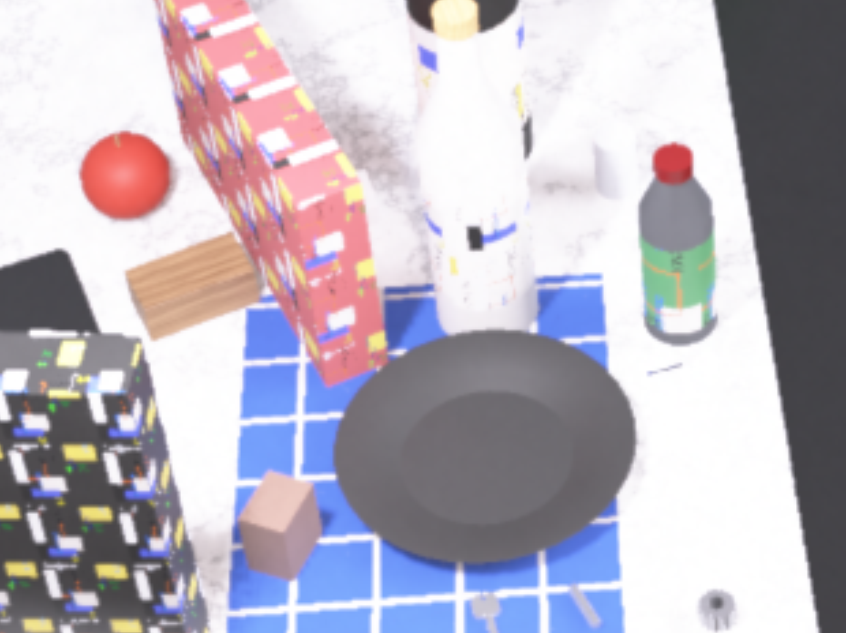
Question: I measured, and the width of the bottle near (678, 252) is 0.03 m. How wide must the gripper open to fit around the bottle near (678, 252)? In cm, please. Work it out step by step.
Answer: Real size ≈ 3.0 cm (given)
There's nothing to calculate: the width is 3.0 cm.
